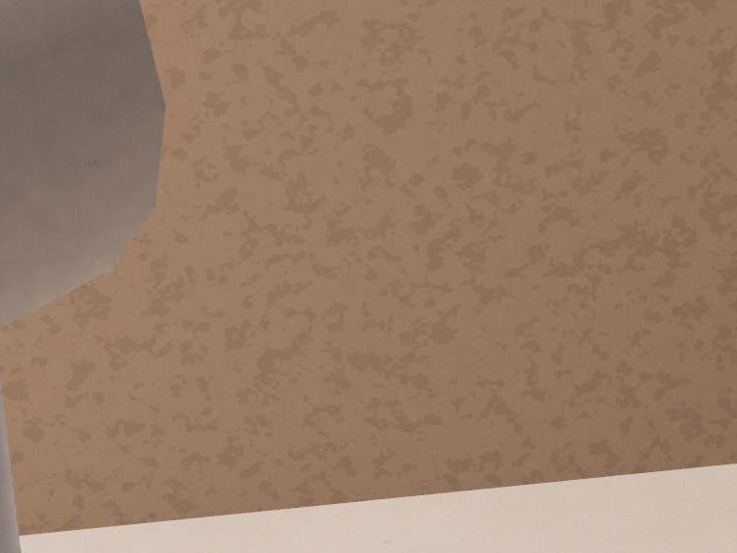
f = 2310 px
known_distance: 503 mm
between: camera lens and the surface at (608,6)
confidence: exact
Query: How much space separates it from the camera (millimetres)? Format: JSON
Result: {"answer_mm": 503}
